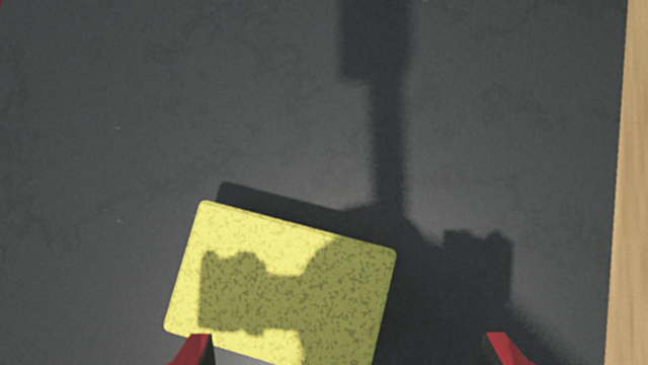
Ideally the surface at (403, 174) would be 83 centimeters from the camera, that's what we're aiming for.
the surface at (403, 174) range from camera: 23 centimeters.
